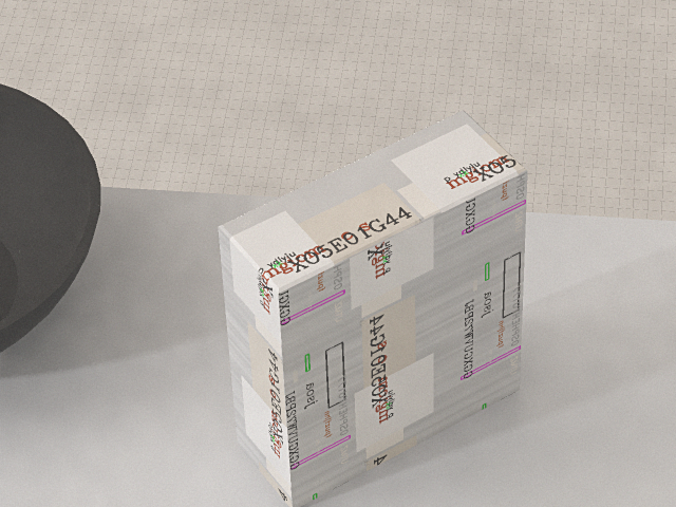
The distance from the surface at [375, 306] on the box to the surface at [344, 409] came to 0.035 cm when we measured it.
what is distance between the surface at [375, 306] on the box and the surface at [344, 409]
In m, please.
Roughly 0.035 m. The 0.035 cm figure must have the wrong number or unit.
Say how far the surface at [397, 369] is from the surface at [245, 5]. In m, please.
~1.307 m.
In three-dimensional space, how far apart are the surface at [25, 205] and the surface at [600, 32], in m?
~1.215 m.
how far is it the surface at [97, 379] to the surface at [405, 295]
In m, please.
~0.112 m.
